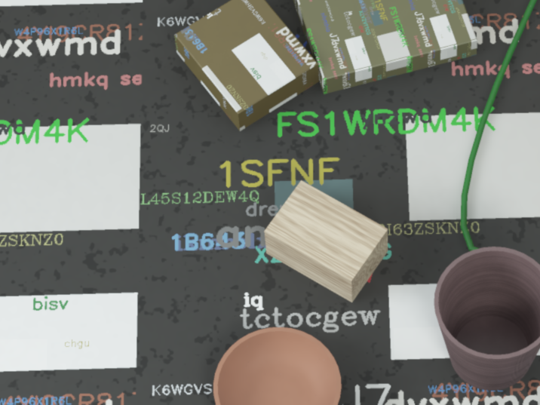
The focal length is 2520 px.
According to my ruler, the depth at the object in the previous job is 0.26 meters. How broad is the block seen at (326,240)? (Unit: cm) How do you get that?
Distance from the camera ≈ 179.3 cm
Endpoints: (277, 212), (375, 268)
Span in pixels = sqrt((375 - 277)^2 + (268 - 212)^2) = 113 px
True span = distance from the camera * span in pixels / focal length = 179.3 * 113 / 2520 = 8.0 cm
